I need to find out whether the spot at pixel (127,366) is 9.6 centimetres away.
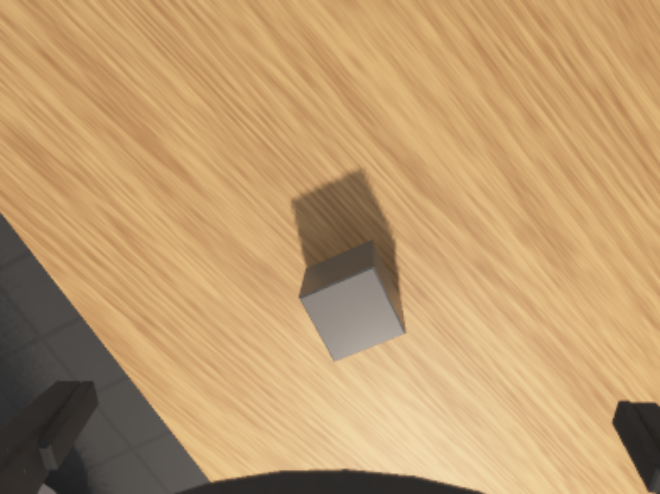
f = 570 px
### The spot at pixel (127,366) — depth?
25.5 centimetres

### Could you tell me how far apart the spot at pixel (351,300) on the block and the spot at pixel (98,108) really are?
11.8 centimetres

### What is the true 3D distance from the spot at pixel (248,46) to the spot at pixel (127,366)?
14.7 centimetres

